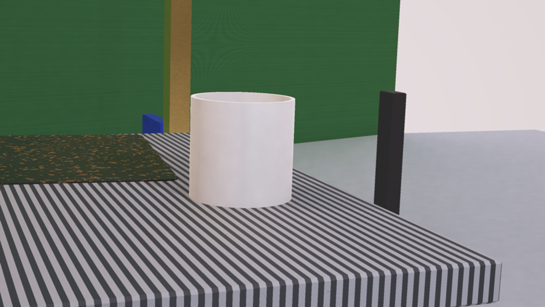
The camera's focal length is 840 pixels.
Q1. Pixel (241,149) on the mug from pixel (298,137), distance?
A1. 4902 mm.

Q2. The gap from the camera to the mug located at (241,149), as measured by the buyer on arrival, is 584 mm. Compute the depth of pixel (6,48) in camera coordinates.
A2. 3765 mm.

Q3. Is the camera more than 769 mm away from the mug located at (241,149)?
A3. Nope.

